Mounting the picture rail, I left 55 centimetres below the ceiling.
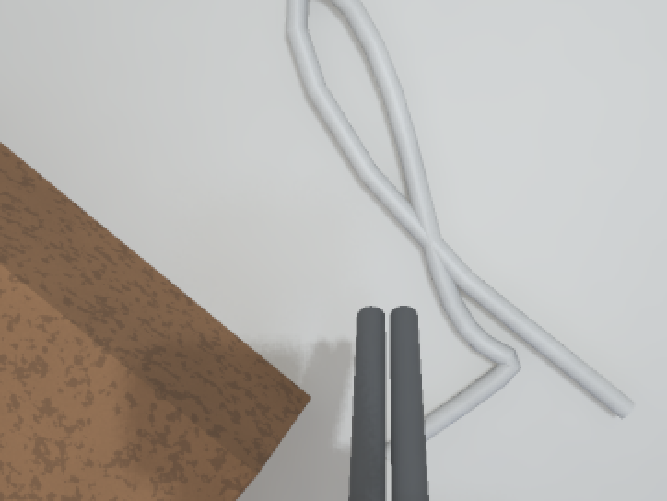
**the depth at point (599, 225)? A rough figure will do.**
19 centimetres

